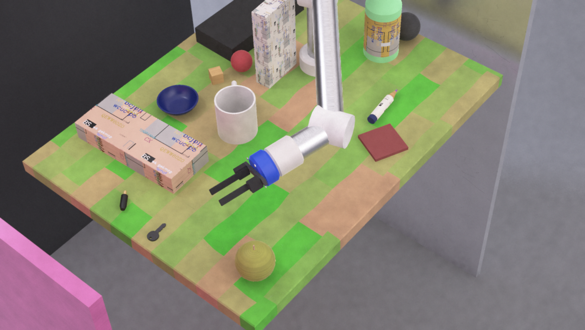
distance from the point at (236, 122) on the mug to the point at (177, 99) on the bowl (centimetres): 17
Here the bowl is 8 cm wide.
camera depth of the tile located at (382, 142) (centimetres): 177
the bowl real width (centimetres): 8
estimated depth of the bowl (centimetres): 187
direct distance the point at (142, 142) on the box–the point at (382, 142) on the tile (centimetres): 44
